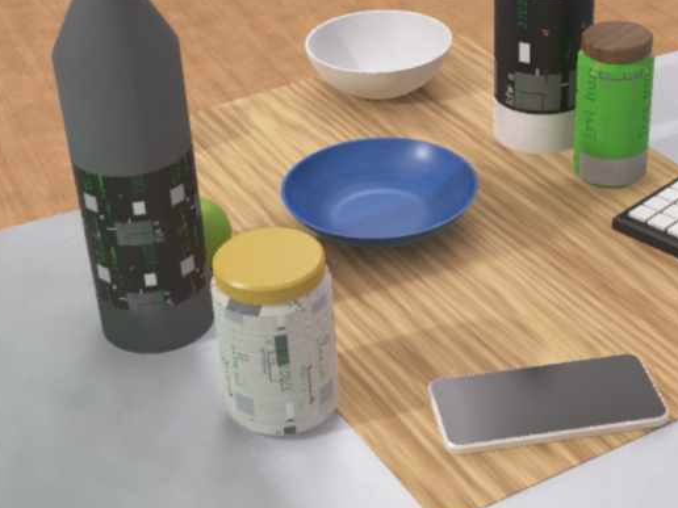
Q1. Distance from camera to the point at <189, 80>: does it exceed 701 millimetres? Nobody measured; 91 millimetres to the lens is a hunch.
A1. yes

